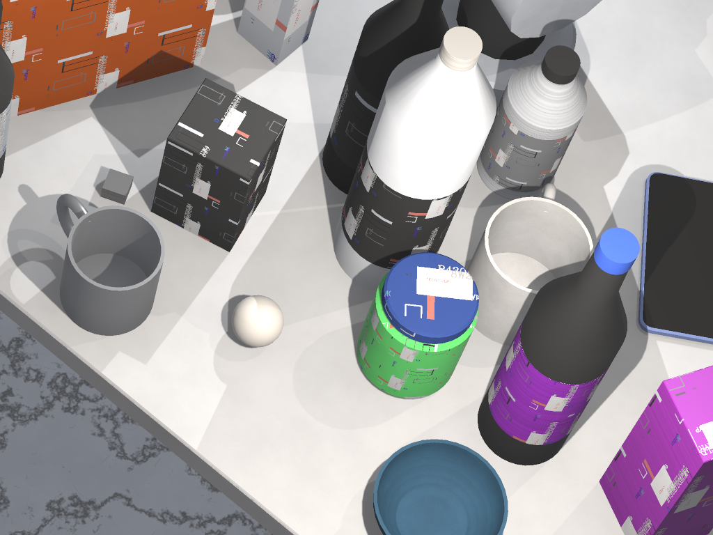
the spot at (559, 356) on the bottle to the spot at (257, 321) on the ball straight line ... 0.27 m
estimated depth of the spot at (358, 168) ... 2.06 m
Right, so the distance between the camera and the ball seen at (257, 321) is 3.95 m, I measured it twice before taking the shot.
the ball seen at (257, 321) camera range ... 3.95 m
